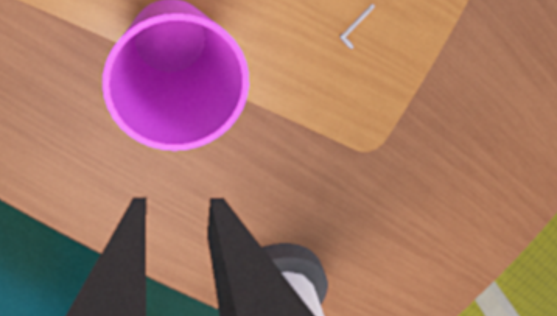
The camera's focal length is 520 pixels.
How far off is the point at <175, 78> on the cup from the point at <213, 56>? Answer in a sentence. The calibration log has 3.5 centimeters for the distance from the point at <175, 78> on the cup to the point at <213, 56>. I get 3.5 centimeters.
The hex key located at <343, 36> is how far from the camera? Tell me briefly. 36.1 centimeters.
